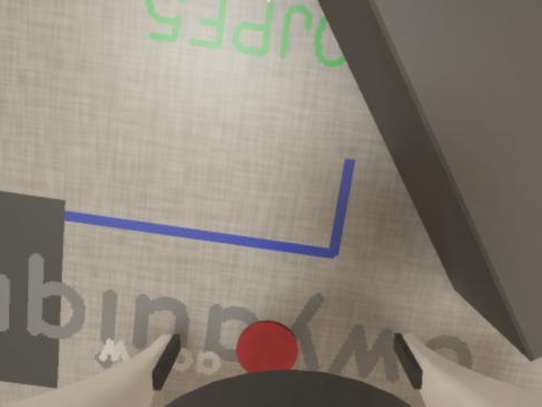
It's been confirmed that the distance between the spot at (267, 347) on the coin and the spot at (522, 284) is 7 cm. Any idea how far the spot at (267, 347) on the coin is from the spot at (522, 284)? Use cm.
7 cm.
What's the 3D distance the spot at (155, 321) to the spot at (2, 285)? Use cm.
Around 4.5 cm.
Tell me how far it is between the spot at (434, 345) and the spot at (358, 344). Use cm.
Around 2.3 cm.
